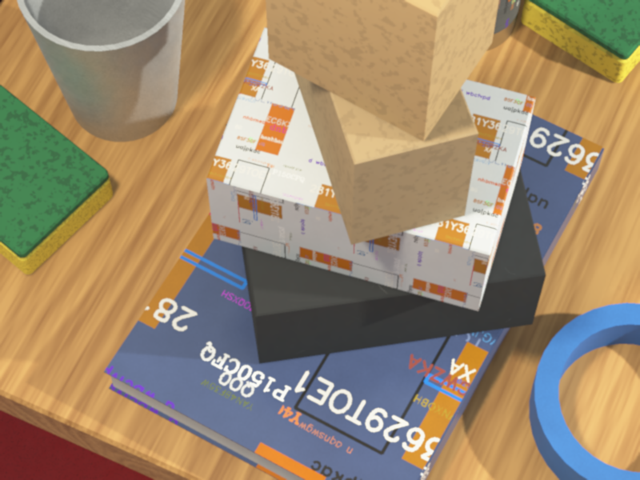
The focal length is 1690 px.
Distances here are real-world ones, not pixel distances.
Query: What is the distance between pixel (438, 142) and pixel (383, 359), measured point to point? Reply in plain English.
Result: 18.7 cm
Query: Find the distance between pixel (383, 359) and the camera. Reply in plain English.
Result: I'd estimate 81.8 cm.
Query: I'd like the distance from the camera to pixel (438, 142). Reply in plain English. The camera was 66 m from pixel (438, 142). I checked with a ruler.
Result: It looks closer to 65.8 cm, so I'd double-check that 66 m.
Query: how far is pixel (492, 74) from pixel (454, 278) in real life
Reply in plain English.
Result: Estimated: 20.7 cm.
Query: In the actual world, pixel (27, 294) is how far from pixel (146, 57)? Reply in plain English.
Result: About 13.8 cm apart.
